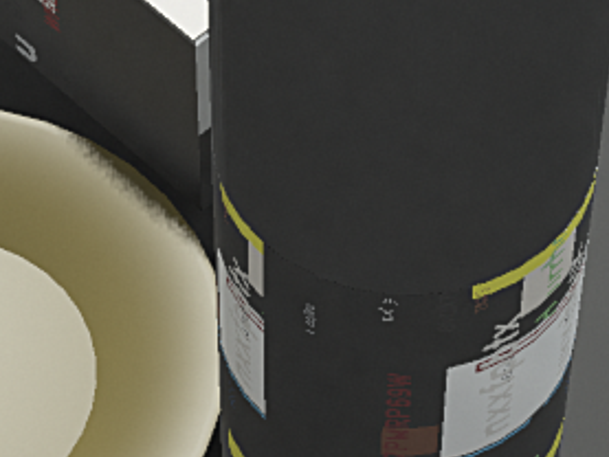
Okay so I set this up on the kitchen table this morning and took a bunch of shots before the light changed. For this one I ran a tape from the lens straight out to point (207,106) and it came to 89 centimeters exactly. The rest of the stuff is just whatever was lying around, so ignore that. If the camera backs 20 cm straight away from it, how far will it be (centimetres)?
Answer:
109 cm
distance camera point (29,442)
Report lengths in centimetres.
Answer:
88 cm
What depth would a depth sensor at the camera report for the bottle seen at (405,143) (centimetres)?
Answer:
68 cm
